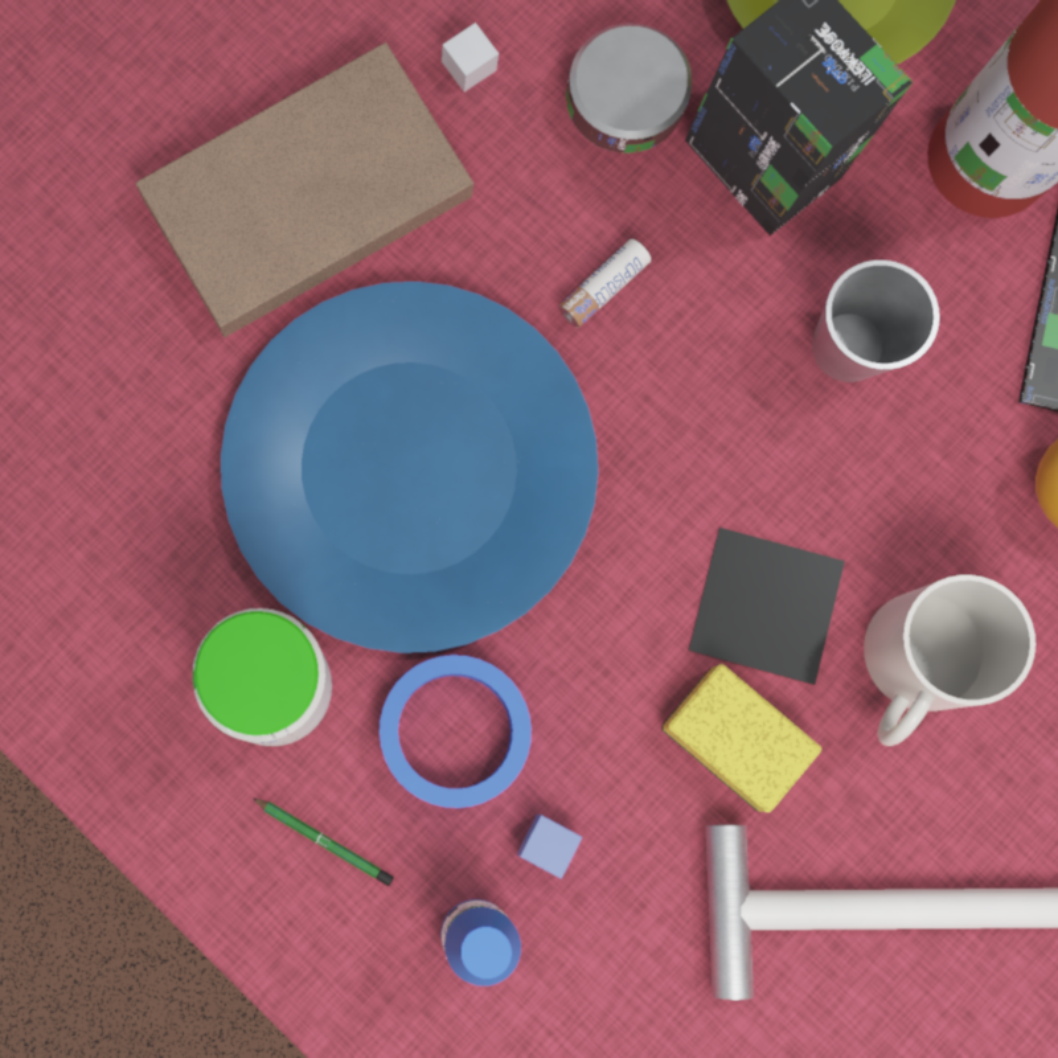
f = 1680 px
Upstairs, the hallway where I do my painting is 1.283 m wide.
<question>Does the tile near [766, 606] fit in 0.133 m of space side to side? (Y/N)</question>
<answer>Y</answer>
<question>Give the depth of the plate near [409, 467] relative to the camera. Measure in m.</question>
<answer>approx. 1.159 m</answer>
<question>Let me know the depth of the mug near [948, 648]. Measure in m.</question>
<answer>approx. 1.132 m</answer>
